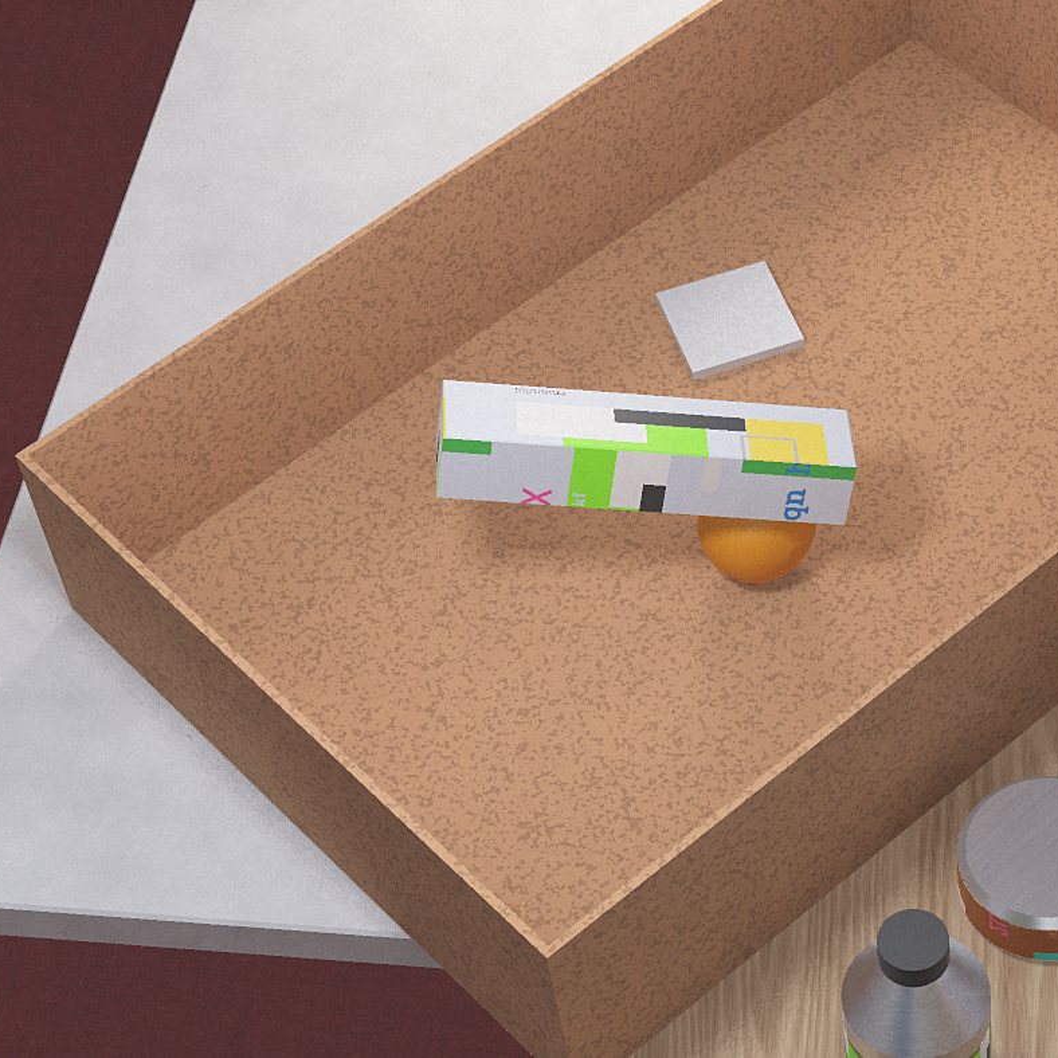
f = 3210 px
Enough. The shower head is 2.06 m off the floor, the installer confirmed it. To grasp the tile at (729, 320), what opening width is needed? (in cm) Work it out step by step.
Distance ≈ 173.5 cm
Edge pixels: (675, 336), (785, 302)
Size in the image = √((785 - 675)² + (336 - 302)²) = 115 px
Real size = distance · size in the image / focal length = 173.5 · 115 / 3210 = 6.2 cm
